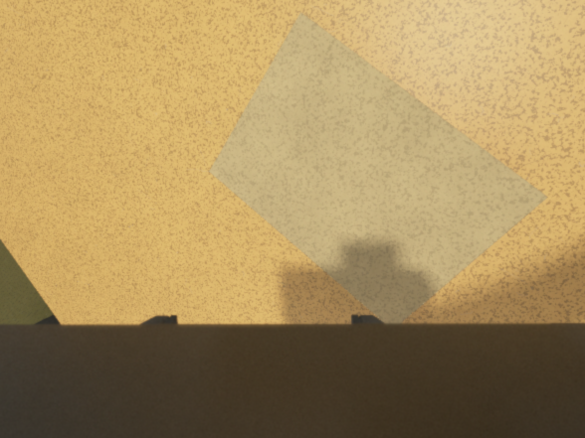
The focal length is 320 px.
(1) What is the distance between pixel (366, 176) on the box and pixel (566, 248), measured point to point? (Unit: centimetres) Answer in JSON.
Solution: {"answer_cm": 18.1}
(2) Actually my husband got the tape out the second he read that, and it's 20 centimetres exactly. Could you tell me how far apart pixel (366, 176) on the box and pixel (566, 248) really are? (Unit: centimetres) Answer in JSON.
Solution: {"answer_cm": 20}
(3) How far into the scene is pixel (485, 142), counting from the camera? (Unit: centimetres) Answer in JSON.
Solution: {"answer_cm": 30}
